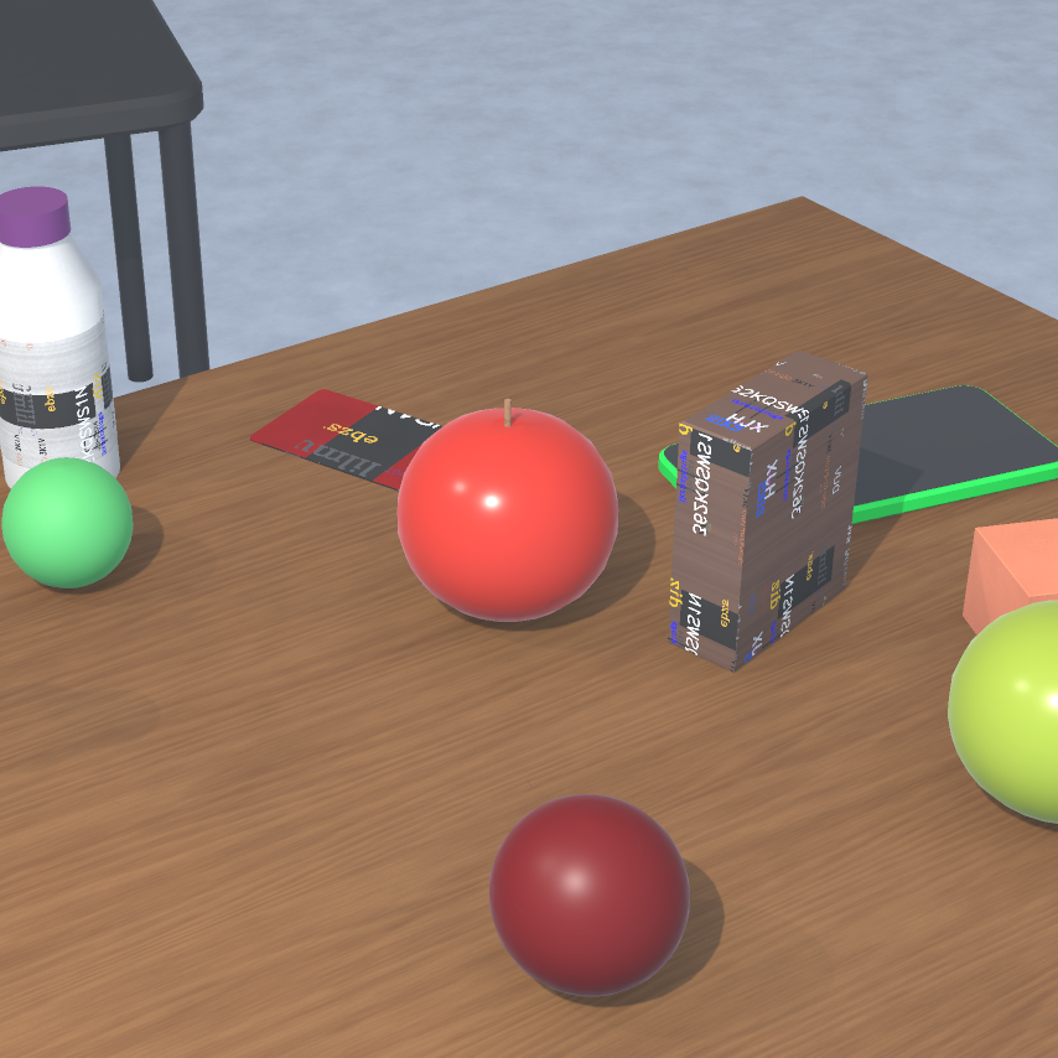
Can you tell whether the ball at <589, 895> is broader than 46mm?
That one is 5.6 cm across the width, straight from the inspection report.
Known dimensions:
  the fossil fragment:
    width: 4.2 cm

Yes

